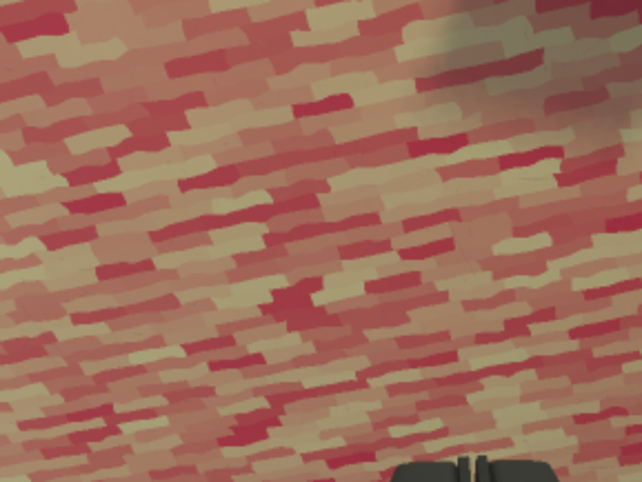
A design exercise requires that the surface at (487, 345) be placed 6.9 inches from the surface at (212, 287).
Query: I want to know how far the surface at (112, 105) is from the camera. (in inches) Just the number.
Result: 18.8
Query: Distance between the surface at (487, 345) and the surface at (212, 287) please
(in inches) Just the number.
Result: 5.6
